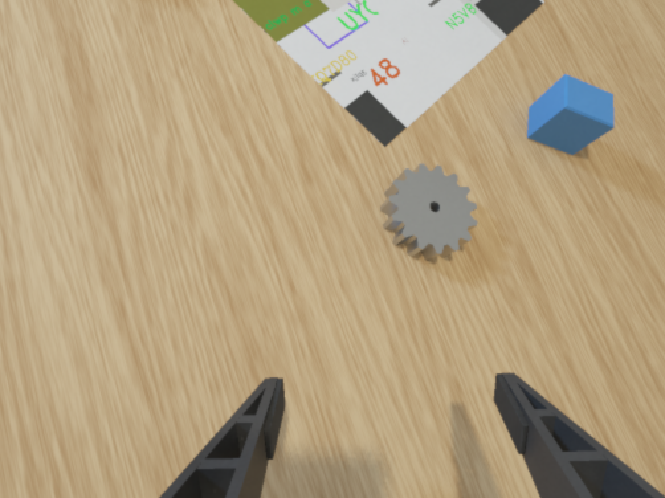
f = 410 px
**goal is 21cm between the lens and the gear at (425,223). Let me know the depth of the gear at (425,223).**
about 21.8cm

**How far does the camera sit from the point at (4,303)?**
about 18cm

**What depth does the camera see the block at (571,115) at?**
about 24.2cm

